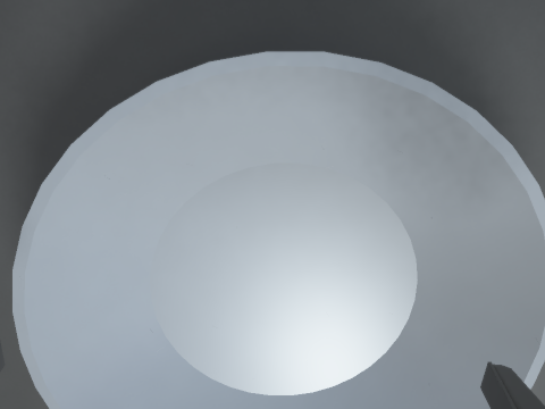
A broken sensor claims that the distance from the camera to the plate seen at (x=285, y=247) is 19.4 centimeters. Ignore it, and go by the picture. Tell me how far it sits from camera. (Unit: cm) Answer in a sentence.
It's about 15.4 centimeters away.

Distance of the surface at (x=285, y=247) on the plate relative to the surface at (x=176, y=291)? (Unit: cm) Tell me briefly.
Roughly 3.5 centimeters in a straight line.

